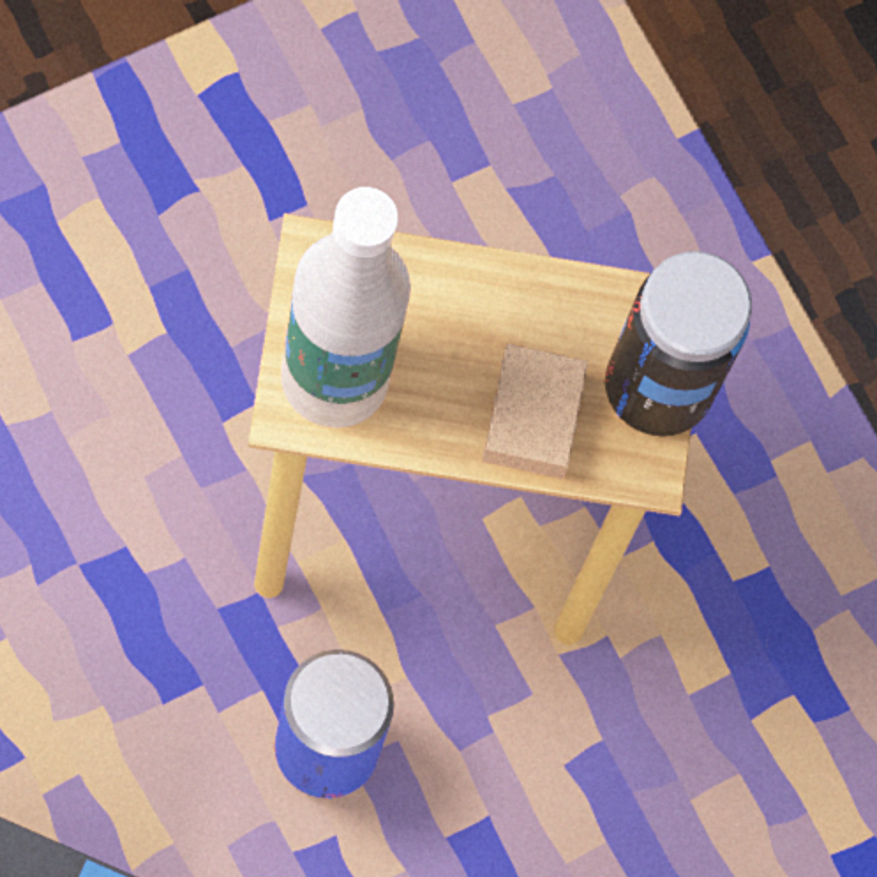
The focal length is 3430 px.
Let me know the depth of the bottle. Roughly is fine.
174 centimetres

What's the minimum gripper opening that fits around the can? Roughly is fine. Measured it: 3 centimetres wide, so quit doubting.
3 centimetres

